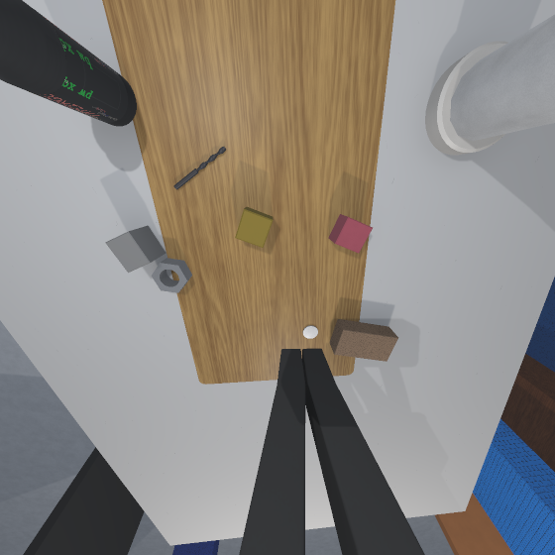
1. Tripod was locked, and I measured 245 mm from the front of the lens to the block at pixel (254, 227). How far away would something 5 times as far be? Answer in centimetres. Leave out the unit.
122.5
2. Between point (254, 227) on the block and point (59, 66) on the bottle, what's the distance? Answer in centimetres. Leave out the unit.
17.8
